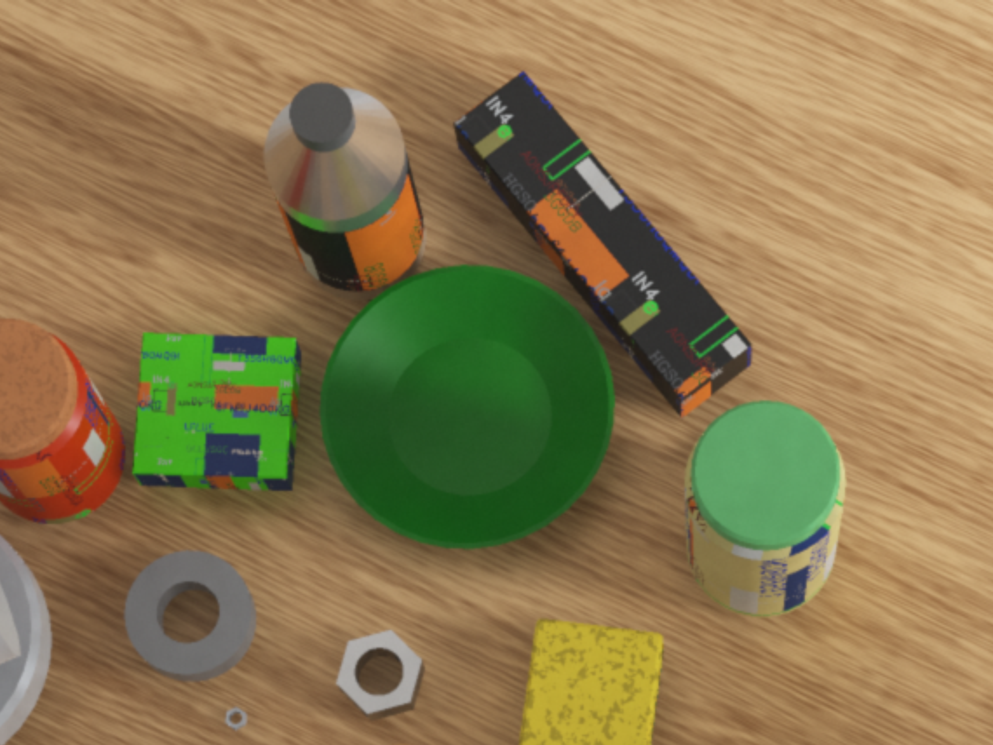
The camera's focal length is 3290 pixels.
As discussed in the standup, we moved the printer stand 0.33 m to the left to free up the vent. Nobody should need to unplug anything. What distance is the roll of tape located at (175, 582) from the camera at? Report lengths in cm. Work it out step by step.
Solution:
Actual span ~ 6.4 cm
Edge pixels: (133, 644), (247, 588)
Apparent span = sqrt((247 - 133)**2 + (644 - 588)**2) = 127 px
Distance from the camera = focal length * actual span / apparent span = 3290 * 6.4 / 127 = 165.8 cm
